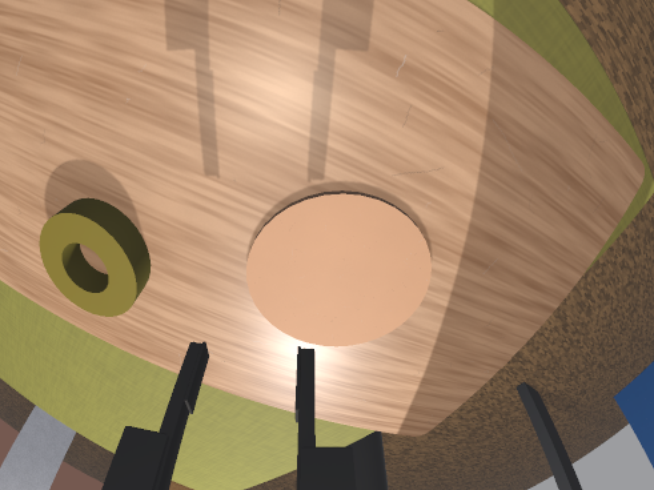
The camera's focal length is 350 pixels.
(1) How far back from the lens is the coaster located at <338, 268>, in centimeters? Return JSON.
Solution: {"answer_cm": 17}
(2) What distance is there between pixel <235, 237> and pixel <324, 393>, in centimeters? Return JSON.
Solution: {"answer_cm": 13.2}
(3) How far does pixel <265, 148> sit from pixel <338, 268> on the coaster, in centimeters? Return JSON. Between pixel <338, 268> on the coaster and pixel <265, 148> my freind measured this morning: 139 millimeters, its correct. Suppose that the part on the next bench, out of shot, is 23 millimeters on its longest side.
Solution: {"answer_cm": 13.9}
